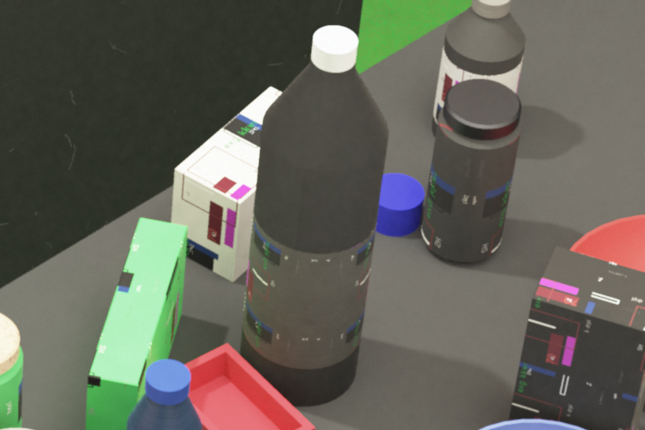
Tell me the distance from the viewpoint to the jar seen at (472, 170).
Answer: 216 centimetres
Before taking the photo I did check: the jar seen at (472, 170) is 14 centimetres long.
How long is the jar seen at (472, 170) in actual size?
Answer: 14 centimetres
